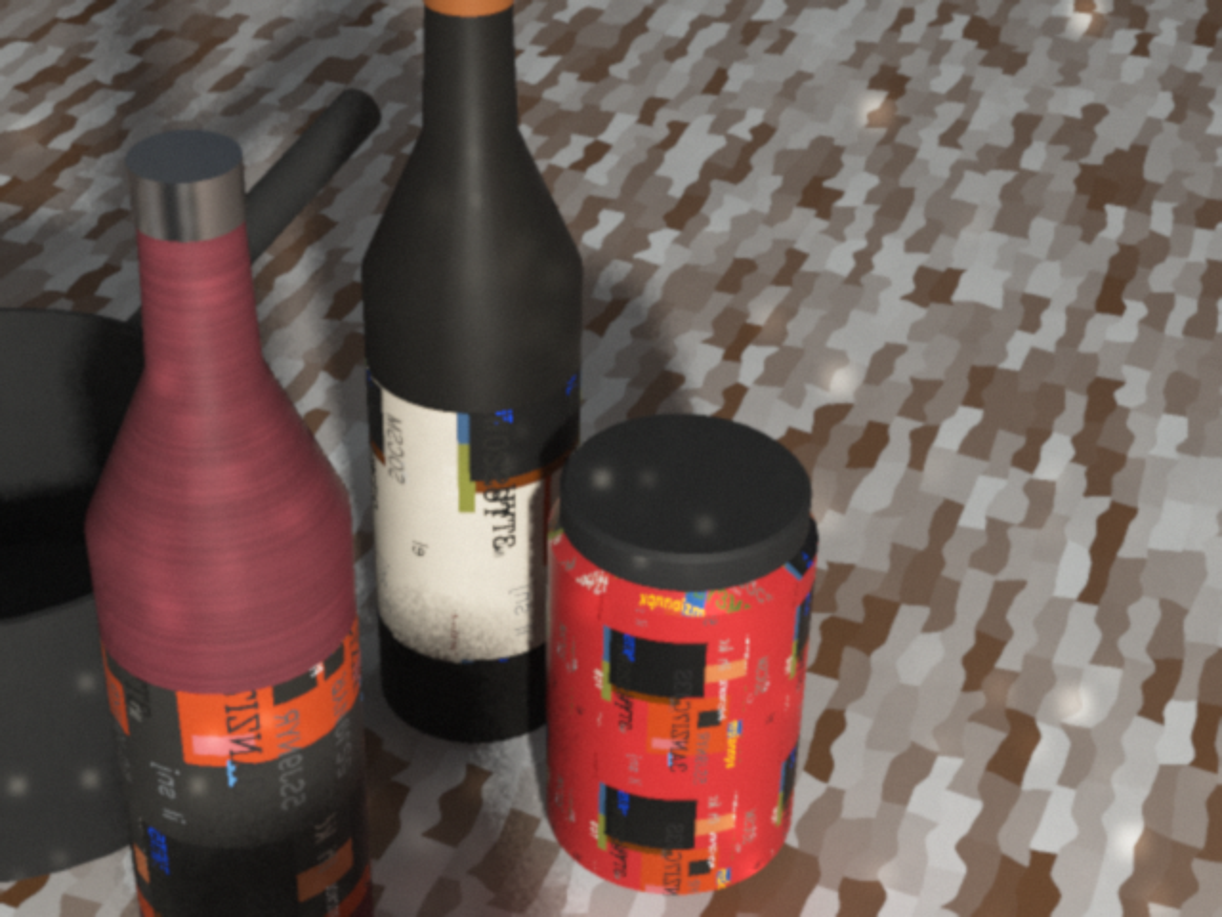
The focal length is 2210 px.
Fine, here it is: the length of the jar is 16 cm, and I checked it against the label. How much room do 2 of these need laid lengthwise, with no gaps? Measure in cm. 32 cm
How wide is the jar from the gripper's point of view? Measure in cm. Roughly 8.3 cm
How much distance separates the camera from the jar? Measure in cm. Roughly 67.6 cm
